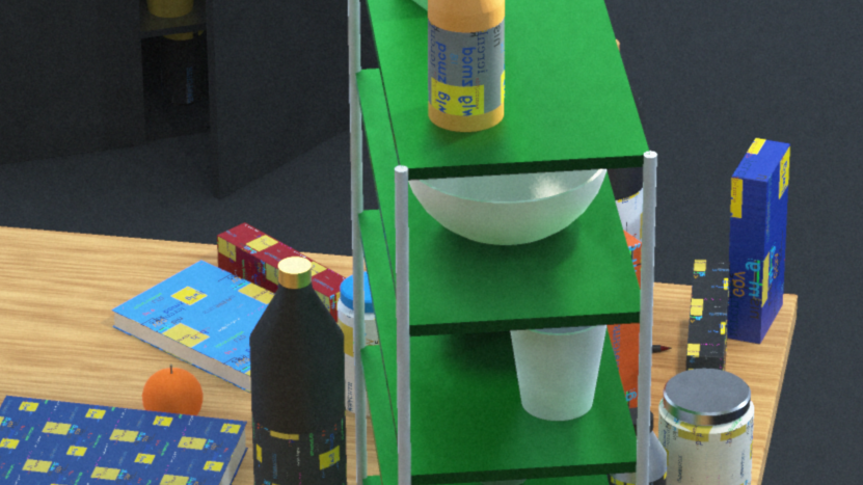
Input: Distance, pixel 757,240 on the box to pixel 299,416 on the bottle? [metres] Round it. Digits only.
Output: 0.6
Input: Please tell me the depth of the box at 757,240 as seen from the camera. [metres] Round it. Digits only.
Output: 4.3
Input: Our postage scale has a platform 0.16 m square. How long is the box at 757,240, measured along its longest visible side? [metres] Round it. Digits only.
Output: 0.2
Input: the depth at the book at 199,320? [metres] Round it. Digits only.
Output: 4.4
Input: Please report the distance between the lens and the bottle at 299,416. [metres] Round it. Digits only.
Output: 4
